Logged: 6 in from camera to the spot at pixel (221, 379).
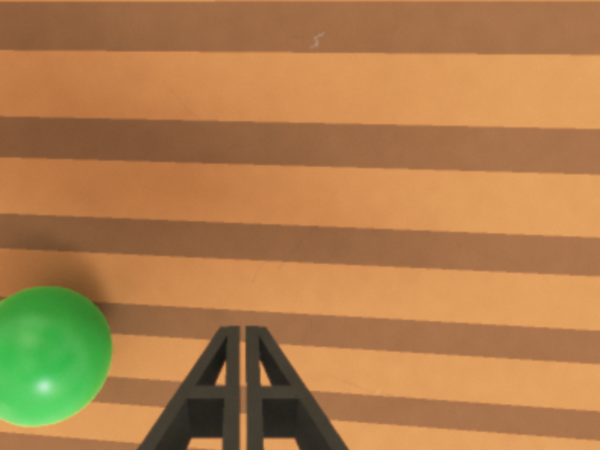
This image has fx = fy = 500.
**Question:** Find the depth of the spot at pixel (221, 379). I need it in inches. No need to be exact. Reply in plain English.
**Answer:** The spot at pixel (221, 379) has a depth from the camera of 6 in.

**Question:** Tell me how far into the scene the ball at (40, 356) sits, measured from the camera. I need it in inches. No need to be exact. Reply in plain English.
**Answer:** The ball at (40, 356) has a depth from the camera of 4 in.

